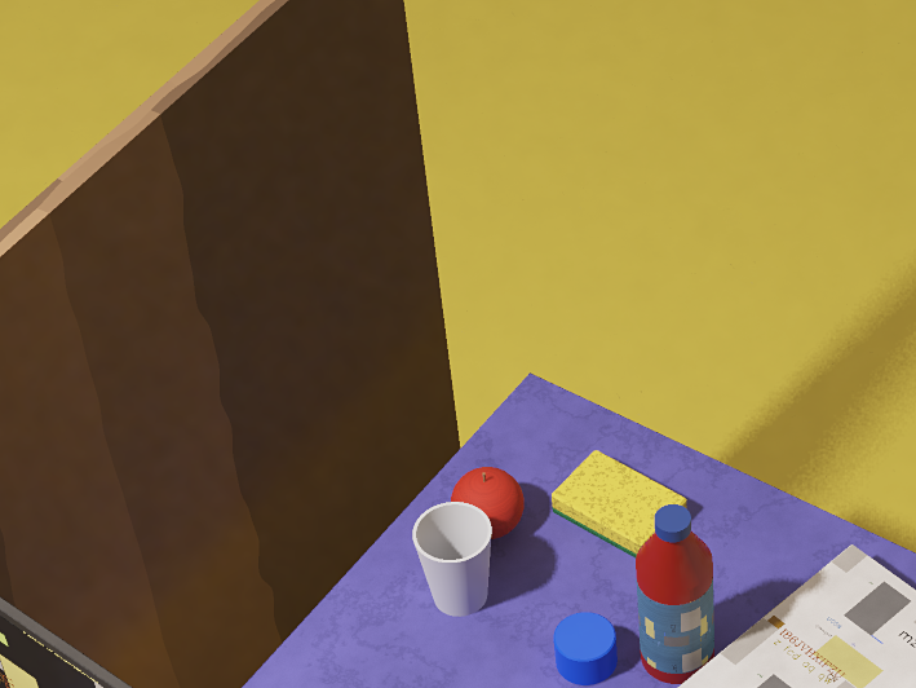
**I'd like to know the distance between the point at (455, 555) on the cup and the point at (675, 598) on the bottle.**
approx 0.25 m

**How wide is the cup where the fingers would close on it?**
About 0.06 m across.

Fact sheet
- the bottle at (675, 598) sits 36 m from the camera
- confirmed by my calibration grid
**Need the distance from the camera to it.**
Roughly 2.22 m. The 36 m figure must have the wrong number or unit.

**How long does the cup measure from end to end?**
Around 0.1 m, longest side.

